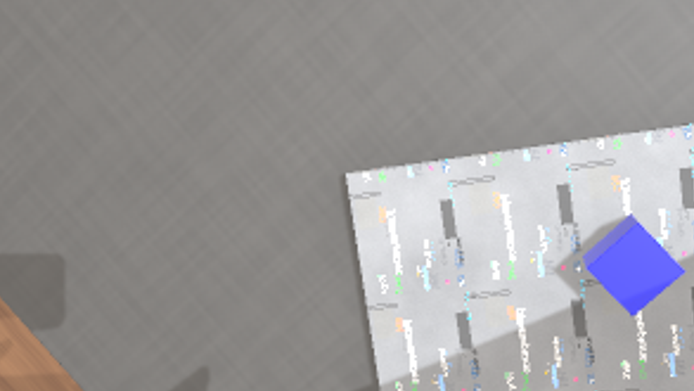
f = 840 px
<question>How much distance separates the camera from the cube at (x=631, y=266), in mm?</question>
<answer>~362 mm</answer>
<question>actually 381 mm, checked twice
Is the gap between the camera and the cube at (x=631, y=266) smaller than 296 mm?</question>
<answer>No</answer>
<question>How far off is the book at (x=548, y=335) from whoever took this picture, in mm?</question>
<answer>~424 mm</answer>
